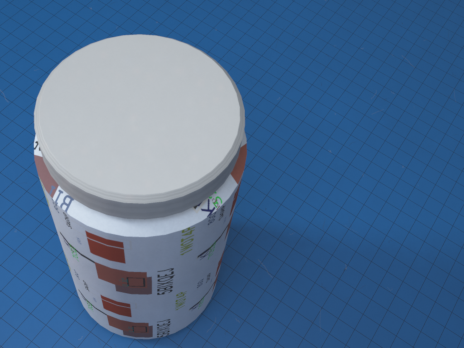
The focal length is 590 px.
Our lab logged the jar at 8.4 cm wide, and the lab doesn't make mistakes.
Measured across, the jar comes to 8.4 cm.
